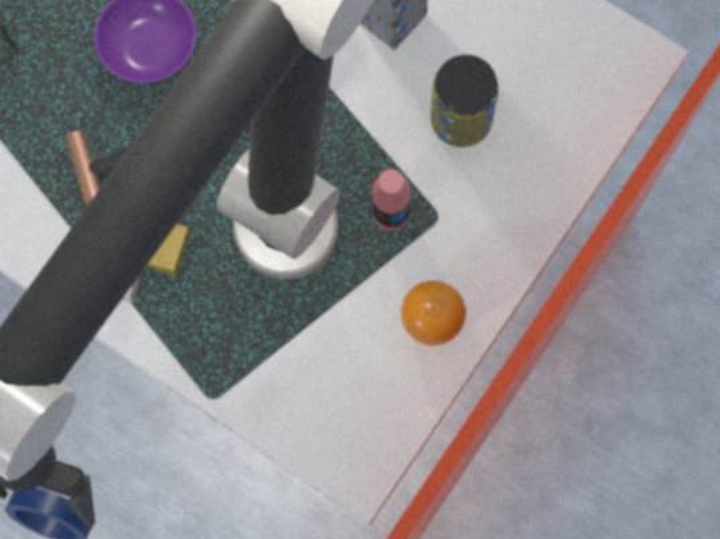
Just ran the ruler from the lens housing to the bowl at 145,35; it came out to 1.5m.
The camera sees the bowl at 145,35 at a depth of 1.5m.
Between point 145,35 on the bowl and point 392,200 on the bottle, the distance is 0.34m.
